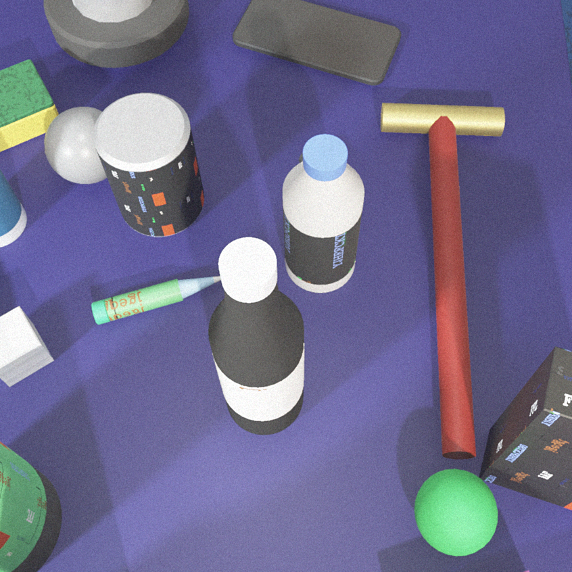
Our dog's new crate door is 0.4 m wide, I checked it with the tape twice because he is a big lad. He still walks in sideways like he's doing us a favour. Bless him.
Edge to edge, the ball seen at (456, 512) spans 0.05 m.
